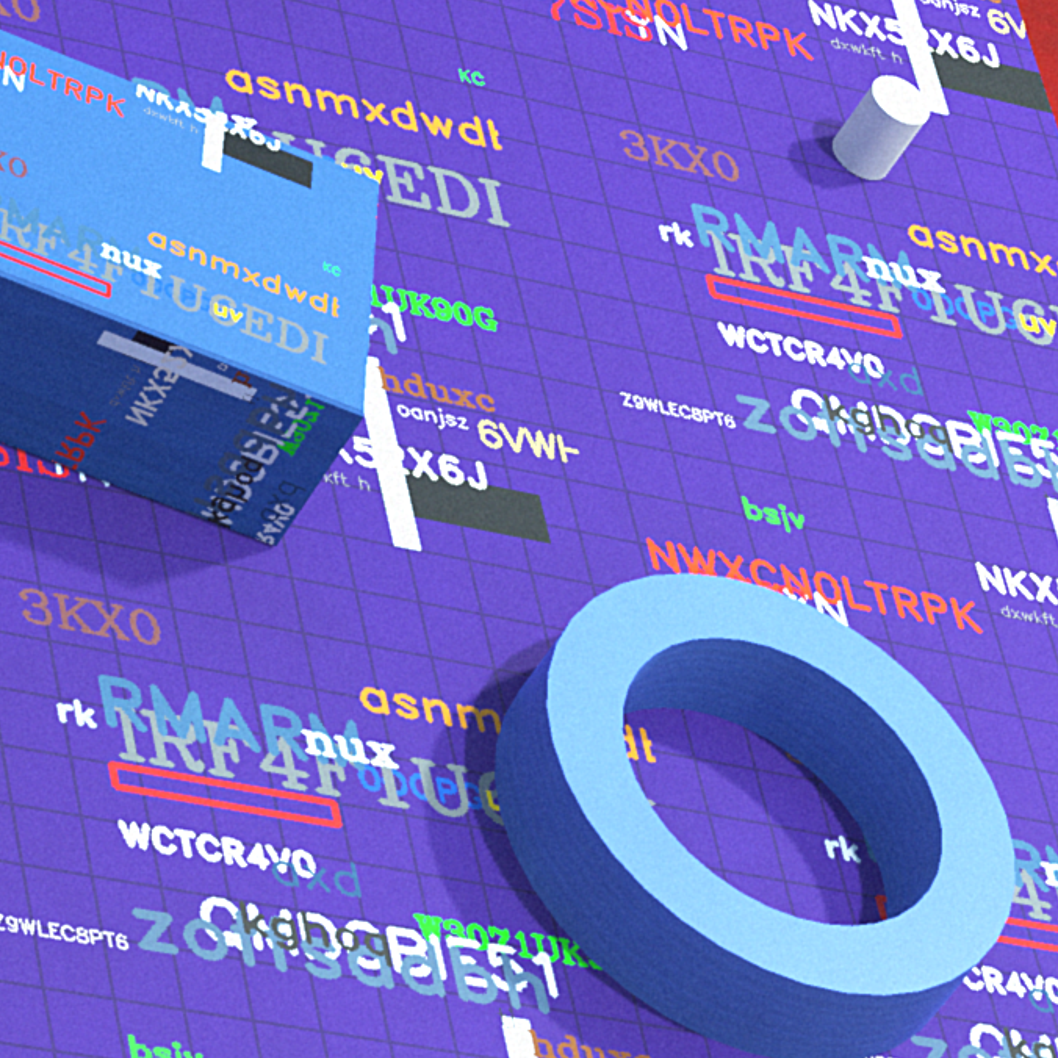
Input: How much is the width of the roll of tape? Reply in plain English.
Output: For the roll of tape, the width is 11 cm.
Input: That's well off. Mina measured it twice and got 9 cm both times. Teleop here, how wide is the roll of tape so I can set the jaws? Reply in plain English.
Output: The span of the roll of tape from edge to edge is 9 cm.
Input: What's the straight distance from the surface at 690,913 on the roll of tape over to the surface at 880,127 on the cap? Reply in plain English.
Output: Taking depth into account, the surface at 690,913 on the roll of tape and the surface at 880,127 on the cap are 24 cm apart.
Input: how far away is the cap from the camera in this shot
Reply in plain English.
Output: The cap has a depth from the camera of 128 cm.
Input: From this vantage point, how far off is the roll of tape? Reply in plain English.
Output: In camera coordinates, the roll of tape has a depth of 110 cm.
